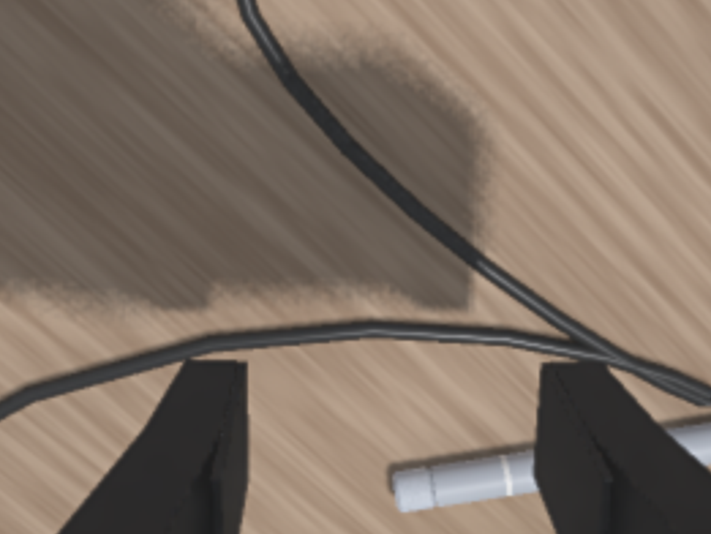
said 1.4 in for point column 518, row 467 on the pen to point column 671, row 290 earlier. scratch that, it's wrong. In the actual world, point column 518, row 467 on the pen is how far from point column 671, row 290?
2 in

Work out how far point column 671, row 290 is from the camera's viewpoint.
8 in

